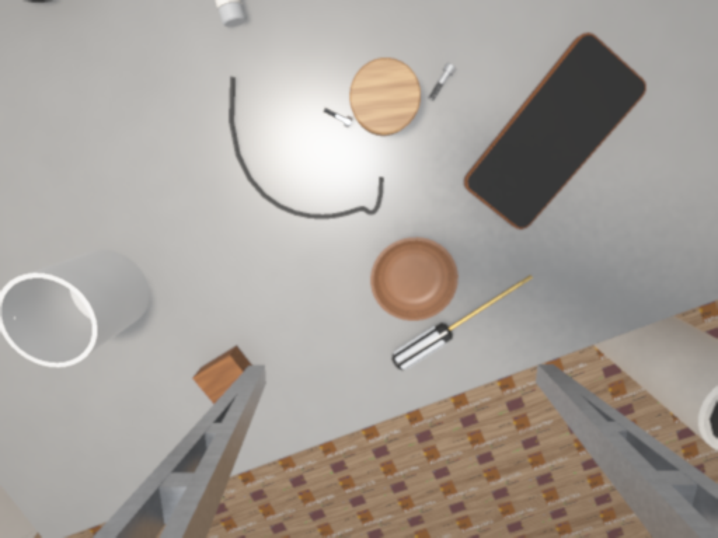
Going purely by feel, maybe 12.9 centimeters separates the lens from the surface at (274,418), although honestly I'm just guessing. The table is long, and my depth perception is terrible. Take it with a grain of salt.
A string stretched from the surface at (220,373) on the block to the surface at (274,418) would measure 7.7 centimeters.
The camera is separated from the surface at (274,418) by 42.2 centimeters.
